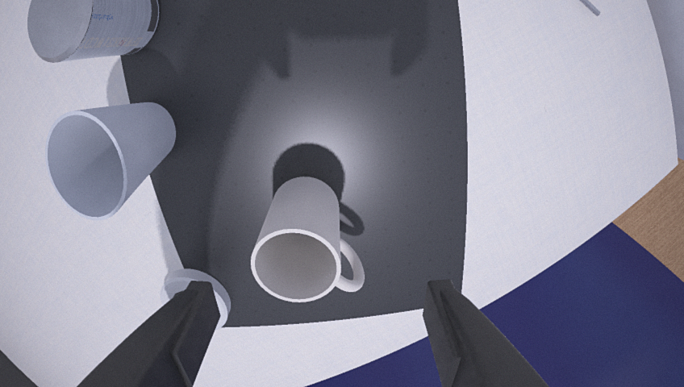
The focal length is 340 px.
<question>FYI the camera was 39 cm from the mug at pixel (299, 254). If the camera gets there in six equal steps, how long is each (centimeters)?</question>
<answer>6.5 cm.</answer>
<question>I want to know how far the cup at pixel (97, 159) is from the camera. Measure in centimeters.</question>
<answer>31.3 cm.</answer>
